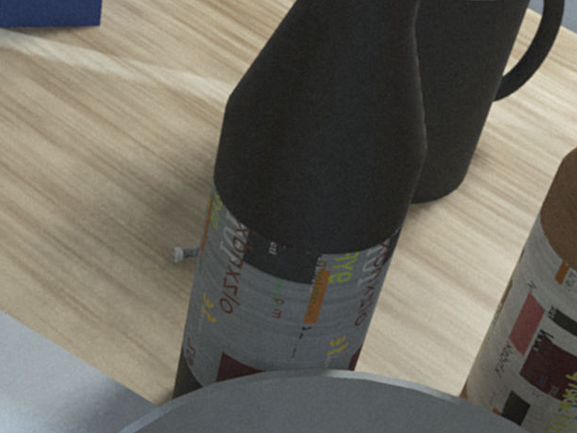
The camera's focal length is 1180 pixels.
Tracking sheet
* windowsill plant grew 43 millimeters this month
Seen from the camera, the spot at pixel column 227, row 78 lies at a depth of 592 millimeters.
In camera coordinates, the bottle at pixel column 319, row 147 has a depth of 318 millimeters.
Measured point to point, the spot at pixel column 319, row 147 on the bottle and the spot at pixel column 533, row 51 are 279 millimeters apart.
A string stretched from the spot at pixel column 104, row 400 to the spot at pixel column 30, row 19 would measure 265 millimeters.
